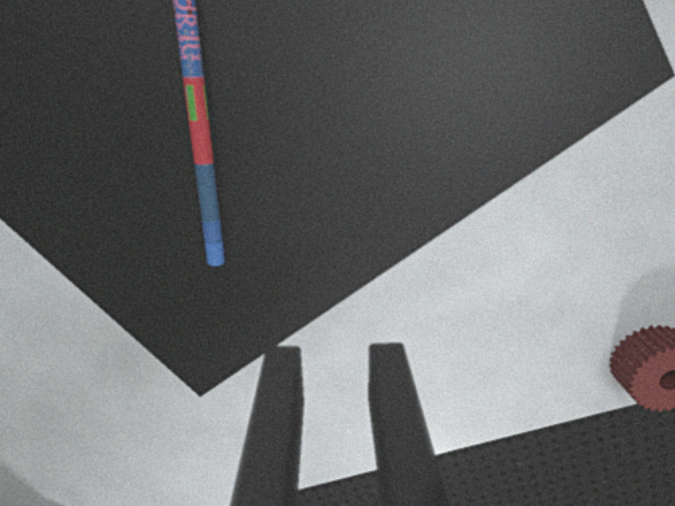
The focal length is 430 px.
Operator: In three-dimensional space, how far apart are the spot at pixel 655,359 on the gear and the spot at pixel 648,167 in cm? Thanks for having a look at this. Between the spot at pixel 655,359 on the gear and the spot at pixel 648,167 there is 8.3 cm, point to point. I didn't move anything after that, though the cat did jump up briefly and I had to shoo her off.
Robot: I get 8.3 cm.
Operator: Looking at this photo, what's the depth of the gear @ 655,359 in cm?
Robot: The camera is 18.6 cm from the gear @ 655,359.
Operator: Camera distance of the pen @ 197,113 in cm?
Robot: The depth is 16.4 cm.
